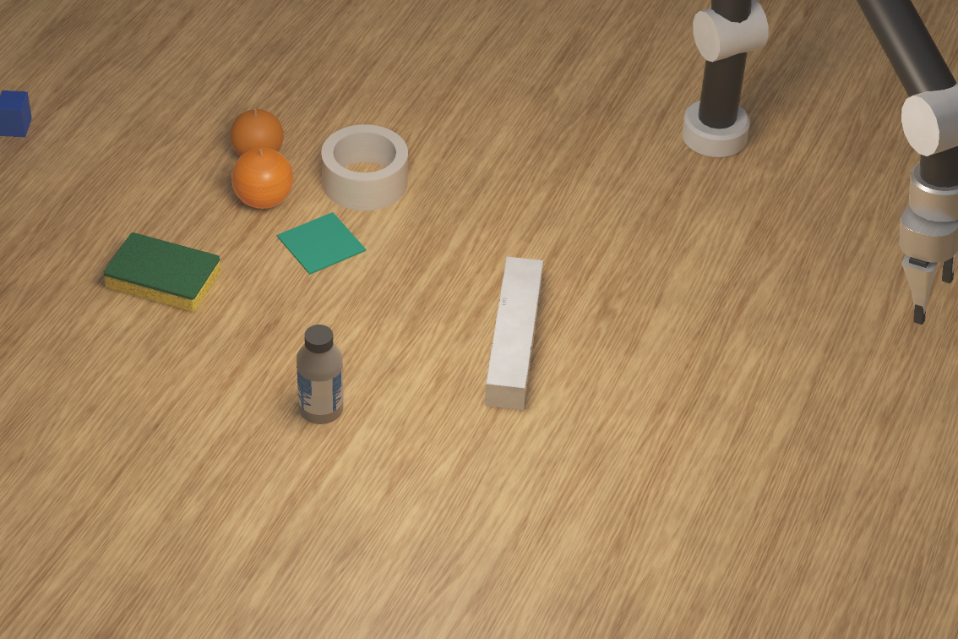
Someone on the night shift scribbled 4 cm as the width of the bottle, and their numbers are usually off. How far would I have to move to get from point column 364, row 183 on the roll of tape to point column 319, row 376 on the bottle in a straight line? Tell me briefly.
approx 35 cm
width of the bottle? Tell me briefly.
Maybe 5 cm.
